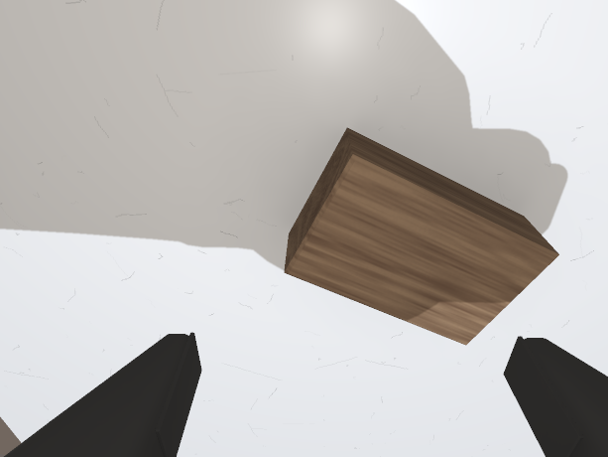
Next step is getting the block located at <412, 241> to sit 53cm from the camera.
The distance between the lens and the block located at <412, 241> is 10.7cm.
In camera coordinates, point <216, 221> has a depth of 13.3cm.
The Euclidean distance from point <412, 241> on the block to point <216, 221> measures 6.6cm.
